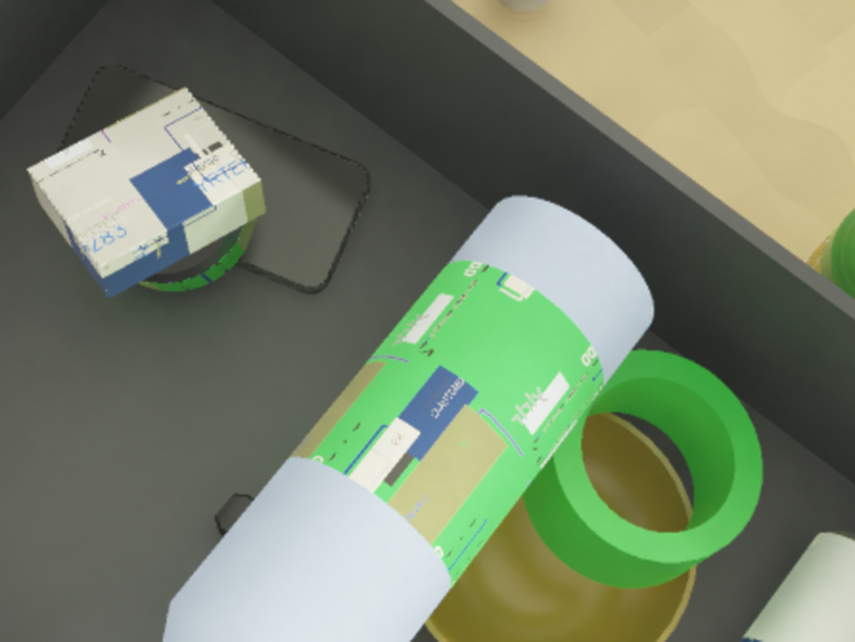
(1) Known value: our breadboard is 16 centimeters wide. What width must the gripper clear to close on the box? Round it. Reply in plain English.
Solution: The true width of the box is 9 centimeters.
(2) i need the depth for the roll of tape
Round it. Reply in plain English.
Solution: The distance from the camera to the roll of tape is 85 centimeters.
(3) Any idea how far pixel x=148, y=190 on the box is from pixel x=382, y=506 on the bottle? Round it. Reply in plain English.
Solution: Measured point to point, pixel x=148, y=190 on the box and pixel x=382, y=506 on the bottle are 22 centimeters apart.
